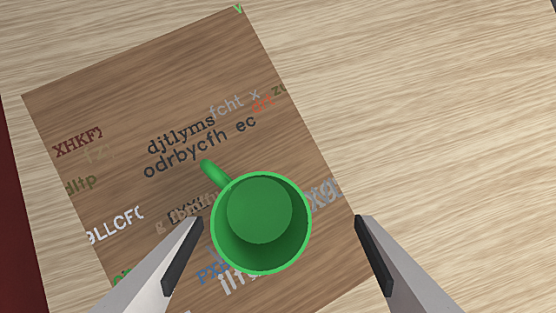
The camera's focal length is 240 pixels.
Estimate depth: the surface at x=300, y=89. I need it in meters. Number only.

0.303

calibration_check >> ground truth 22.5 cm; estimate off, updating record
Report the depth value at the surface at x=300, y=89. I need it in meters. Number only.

0.225

